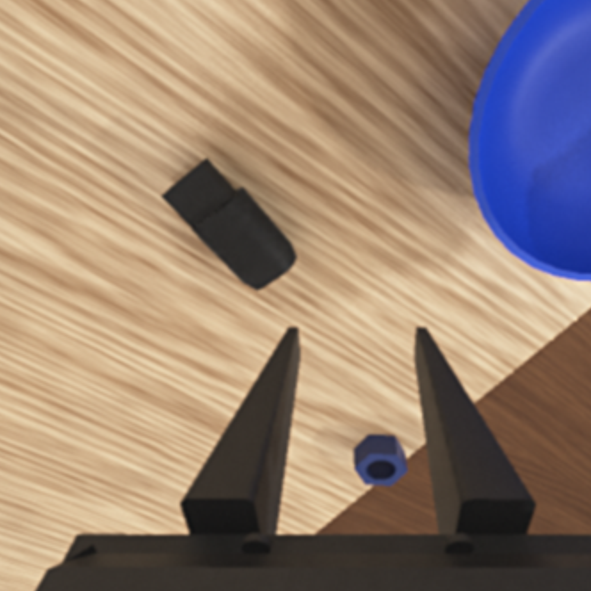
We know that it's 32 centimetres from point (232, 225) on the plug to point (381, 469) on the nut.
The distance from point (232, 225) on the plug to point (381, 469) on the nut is 32 centimetres.
